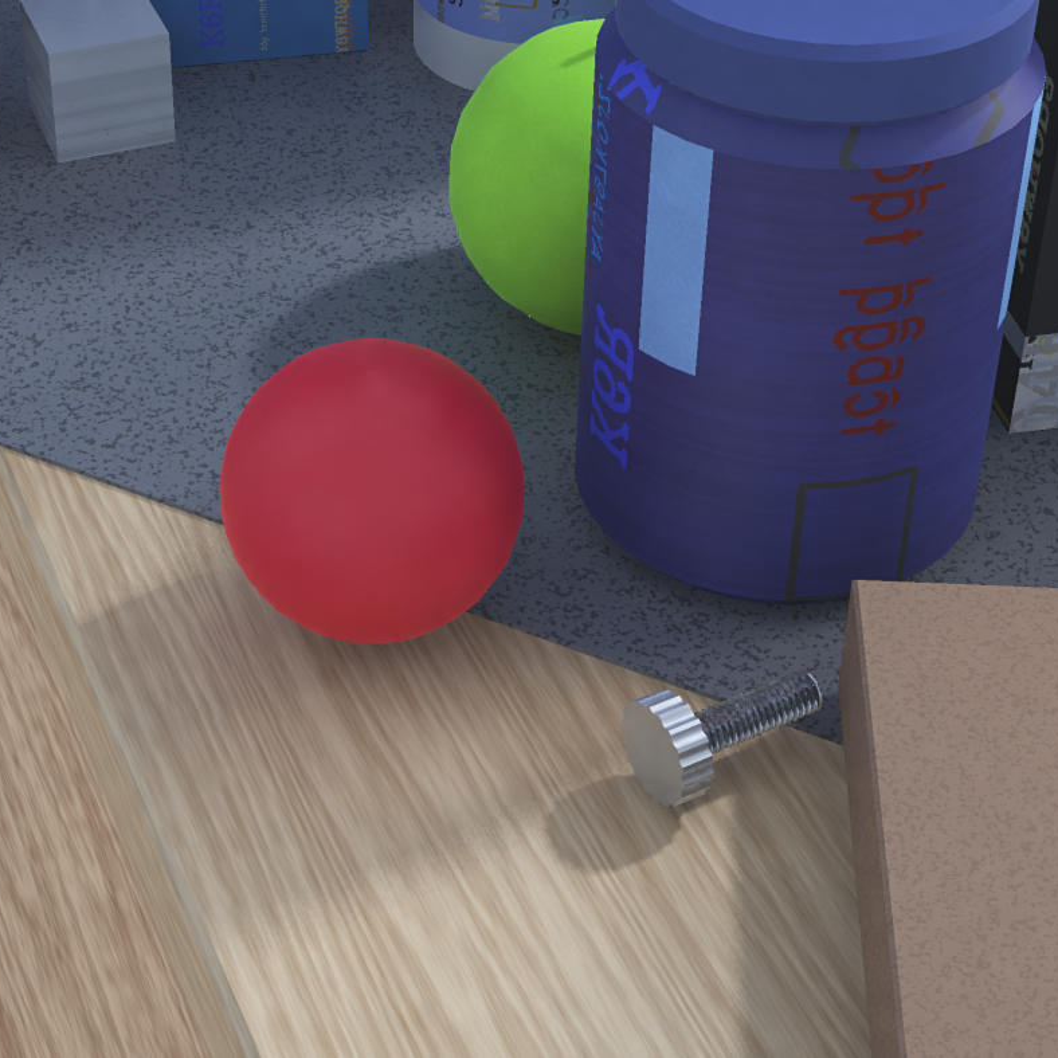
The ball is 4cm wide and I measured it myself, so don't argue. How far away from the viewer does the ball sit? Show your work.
Actual size = 4.0 cm (your figure)
Edge pixels: (220, 491), (522, 491)
Size in the image = 522 - 220 = 302 px
Focal length ≈ 2720 px
Distance from the camera = focal length * actual size / size in the image = 2720 * 4.0 / 302 = 36.0 cm
